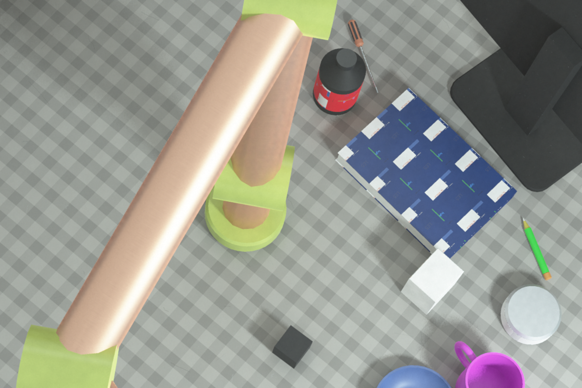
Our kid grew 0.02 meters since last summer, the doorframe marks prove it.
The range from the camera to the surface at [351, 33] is 2.42 meters.
